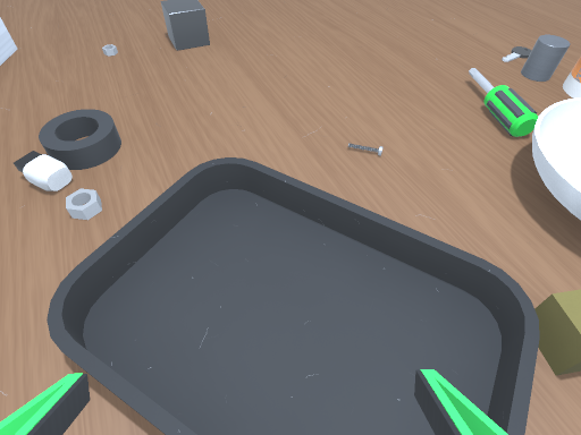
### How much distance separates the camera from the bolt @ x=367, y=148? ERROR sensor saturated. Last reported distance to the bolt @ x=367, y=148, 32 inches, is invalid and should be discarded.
11.8 inches

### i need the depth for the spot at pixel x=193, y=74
15 inches

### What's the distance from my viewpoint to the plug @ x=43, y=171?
10 inches

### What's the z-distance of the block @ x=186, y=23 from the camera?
15.7 inches

